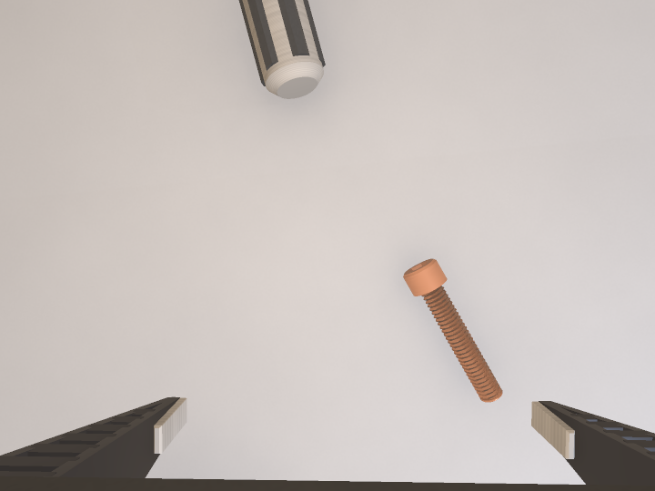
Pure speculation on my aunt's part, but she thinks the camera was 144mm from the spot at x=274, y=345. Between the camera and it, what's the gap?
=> about 124mm
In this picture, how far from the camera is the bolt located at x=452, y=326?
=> about 114mm
